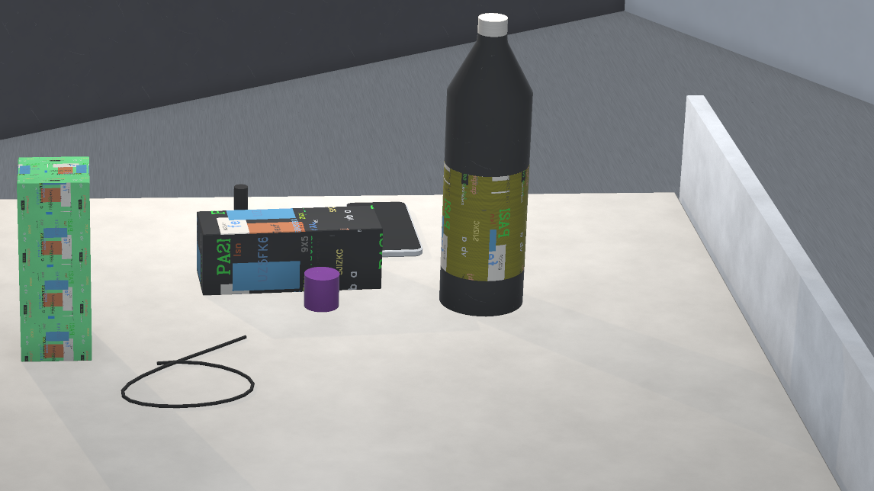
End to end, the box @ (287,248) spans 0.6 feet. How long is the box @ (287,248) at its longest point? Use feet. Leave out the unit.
0.6
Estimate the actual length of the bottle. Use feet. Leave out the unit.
1
